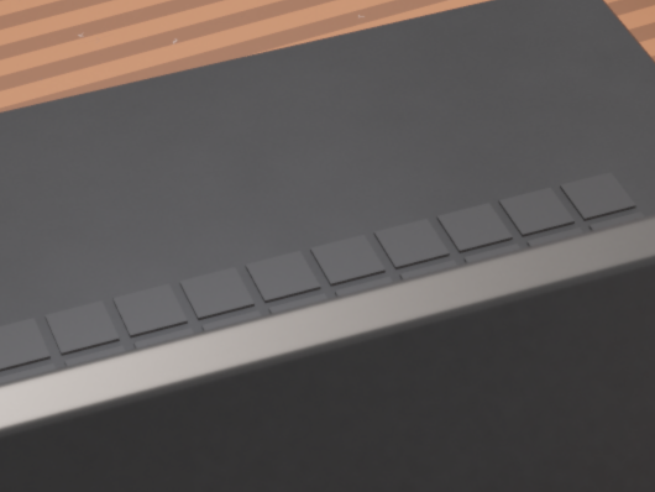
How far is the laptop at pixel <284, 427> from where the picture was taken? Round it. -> 0.38 m.
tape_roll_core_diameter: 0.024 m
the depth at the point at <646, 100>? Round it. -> 0.71 m.
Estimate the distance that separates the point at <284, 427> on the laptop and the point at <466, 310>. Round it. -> 0.04 m.
